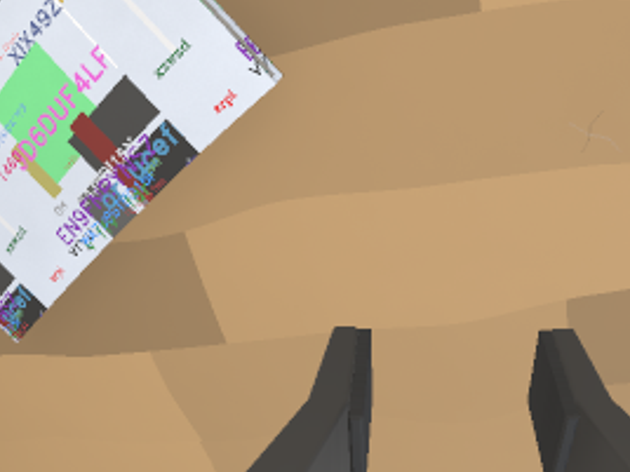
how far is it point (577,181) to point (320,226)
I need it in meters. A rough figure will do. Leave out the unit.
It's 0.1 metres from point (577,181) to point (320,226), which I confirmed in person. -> 0.1
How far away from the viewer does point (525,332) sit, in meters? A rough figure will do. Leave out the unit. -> 0.24
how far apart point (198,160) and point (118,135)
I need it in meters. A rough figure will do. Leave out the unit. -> 0.03
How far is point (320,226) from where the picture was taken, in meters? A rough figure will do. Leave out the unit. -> 0.23
